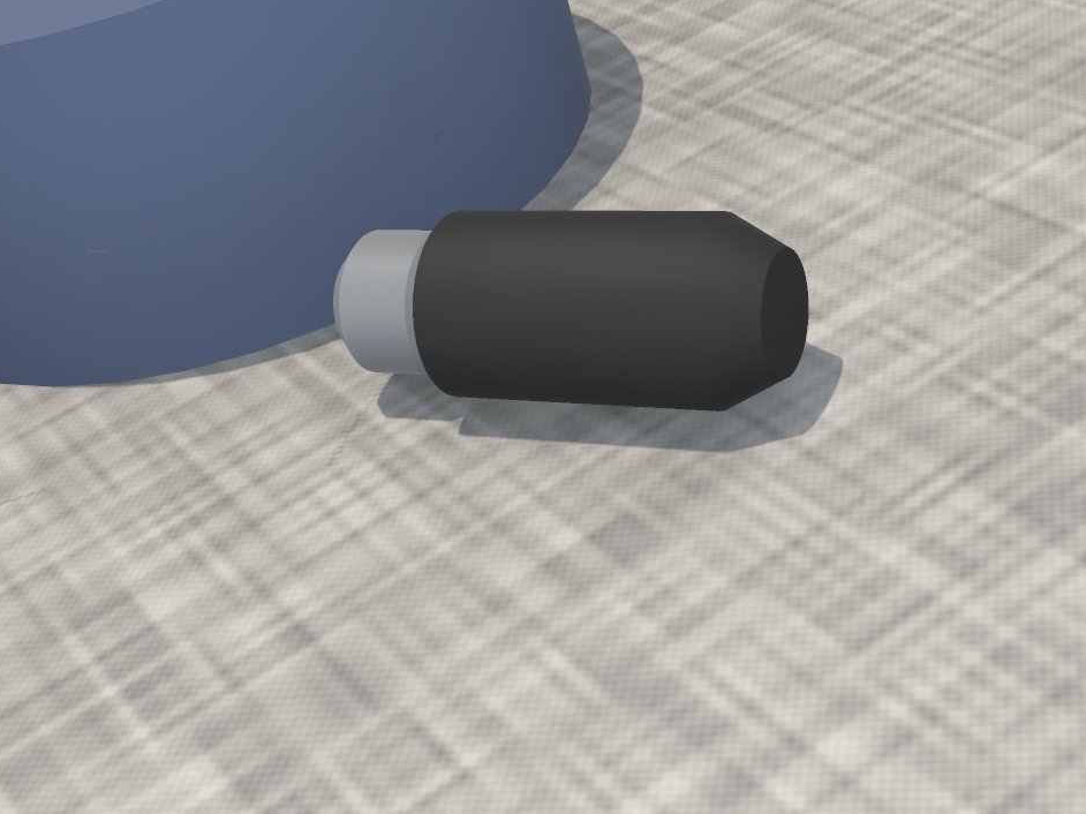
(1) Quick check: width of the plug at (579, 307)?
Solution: 21 millimeters.
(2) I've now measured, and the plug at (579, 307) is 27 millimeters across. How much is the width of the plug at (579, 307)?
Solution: 27 millimeters.
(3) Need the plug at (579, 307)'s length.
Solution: 70 millimeters.
